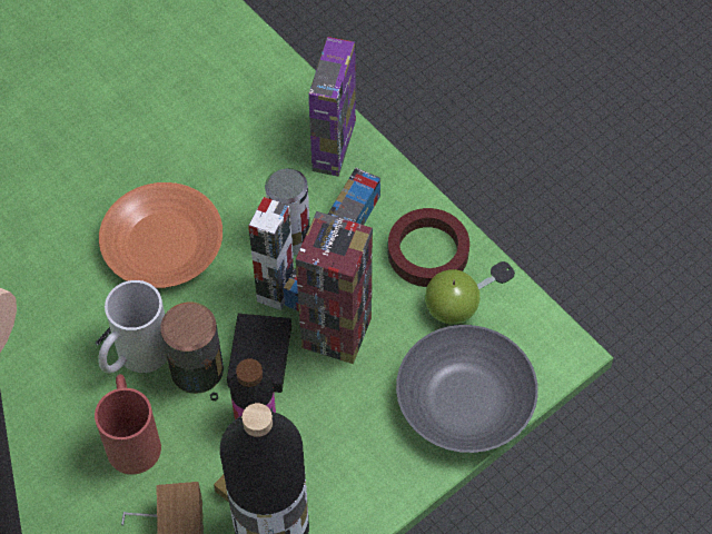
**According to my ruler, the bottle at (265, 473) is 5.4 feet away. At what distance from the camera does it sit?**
5.4 feet

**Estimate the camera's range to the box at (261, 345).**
around 6.5 feet

